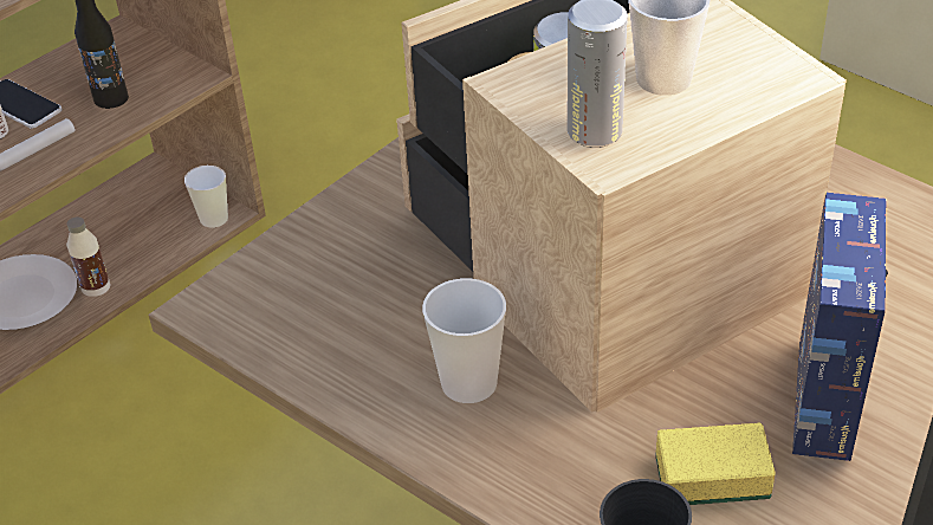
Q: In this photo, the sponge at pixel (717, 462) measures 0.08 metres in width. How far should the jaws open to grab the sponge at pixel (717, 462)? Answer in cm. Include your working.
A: True size = 8.0 cm (your figure)
There's nothing to calculate: the width is 8.0 cm.
